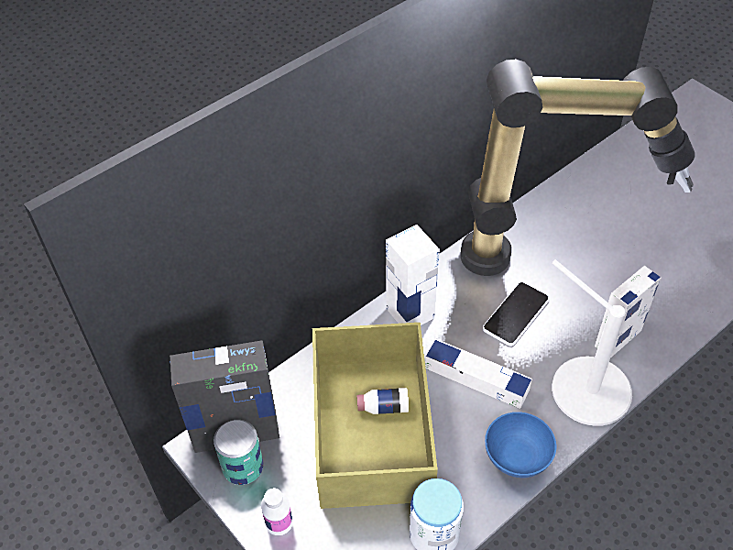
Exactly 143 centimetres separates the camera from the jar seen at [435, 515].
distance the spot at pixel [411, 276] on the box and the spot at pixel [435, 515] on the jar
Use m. 0.45 meters
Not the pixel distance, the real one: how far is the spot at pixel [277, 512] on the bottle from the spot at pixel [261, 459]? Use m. 0.14 meters
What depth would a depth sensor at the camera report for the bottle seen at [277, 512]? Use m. 1.5 meters
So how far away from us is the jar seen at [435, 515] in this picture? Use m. 1.43 meters
